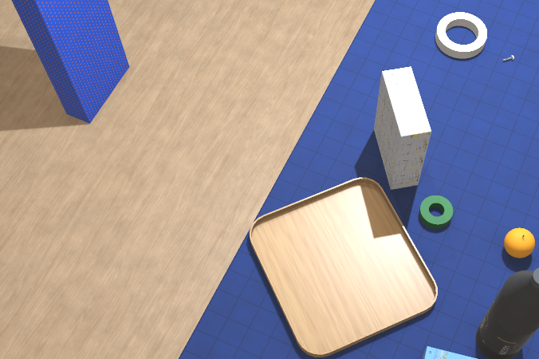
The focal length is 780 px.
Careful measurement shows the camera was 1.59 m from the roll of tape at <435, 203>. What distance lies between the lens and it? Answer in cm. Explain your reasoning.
Depth ≈ 159.0 cm, as given
No estimate is needed, so the answer is 159.0 cm.
